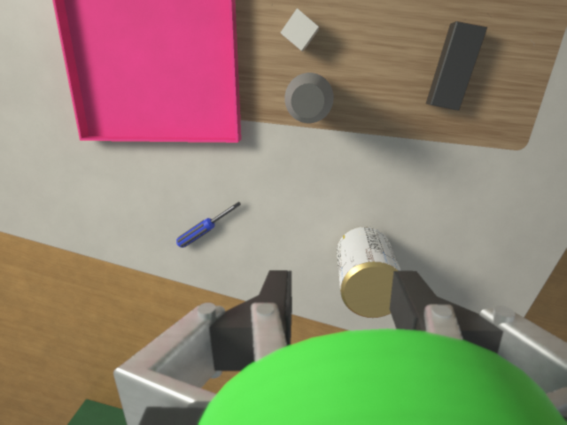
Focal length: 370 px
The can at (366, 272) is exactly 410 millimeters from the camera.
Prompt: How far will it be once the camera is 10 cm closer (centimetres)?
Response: 31 cm

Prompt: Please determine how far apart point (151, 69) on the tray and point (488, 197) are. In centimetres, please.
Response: 46 cm

